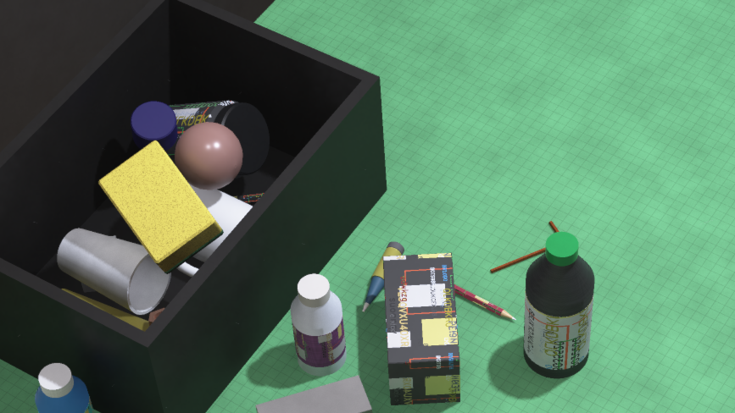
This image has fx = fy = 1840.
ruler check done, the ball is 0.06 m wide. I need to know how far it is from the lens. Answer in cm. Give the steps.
True size ≈ 6.0 cm (your figure)
Edges: (182, 175), (235, 136)
Apparent size = √((235 - 182)² + (175 - 136)²) = 66 px
Depth = focal length × true size / apparent size = 1840 × 6.0 / 66 = 167.3 cm
